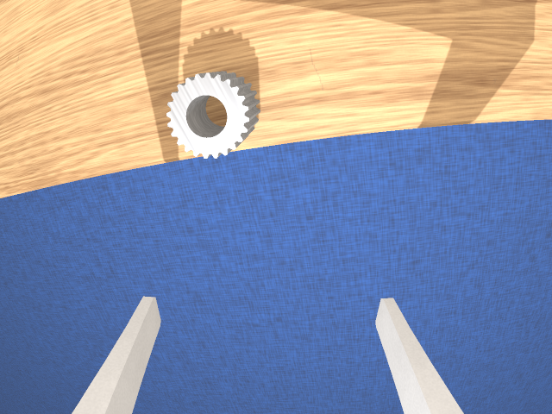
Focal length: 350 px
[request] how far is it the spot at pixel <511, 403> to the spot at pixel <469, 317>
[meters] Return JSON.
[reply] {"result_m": 0.809}
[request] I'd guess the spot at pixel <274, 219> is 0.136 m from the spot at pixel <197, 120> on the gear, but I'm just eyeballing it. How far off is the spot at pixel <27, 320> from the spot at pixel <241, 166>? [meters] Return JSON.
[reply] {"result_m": 1.535}
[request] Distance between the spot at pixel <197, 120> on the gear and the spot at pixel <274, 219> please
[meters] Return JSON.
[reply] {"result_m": 0.911}
